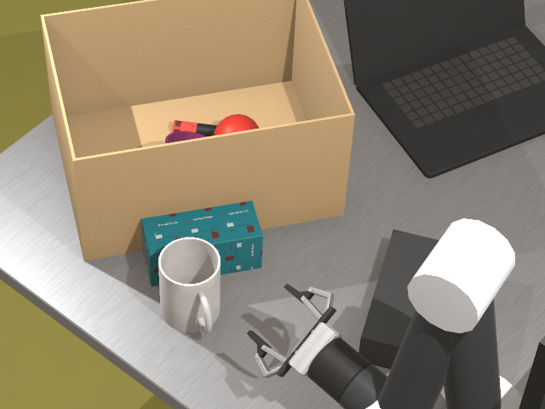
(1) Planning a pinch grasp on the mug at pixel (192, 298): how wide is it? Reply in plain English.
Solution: Looks like 0.08 m.
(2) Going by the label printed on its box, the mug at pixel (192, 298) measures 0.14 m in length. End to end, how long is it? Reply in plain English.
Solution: 0.14 m, as you mentioned.
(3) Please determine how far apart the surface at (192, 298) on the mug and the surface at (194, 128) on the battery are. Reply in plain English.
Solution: Straight line: 0.39 m.
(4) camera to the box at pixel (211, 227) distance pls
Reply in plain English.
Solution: The depth is 2.12 m.
